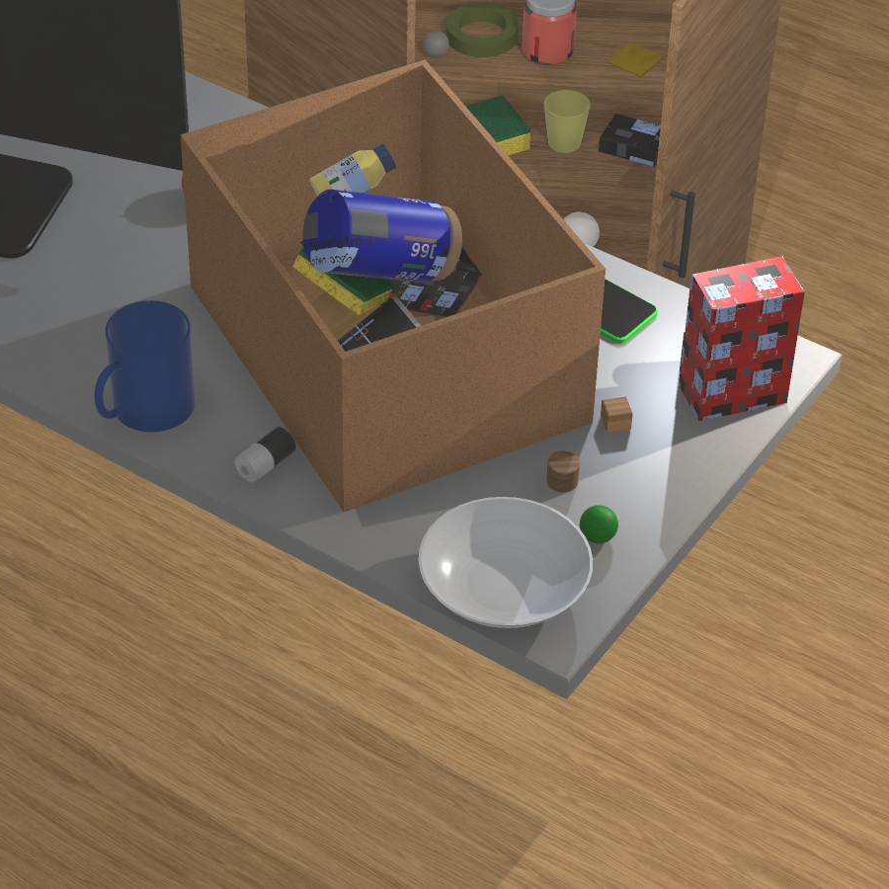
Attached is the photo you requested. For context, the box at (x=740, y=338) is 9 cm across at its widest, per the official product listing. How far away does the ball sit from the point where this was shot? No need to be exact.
198 cm
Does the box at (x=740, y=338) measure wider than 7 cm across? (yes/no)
yes
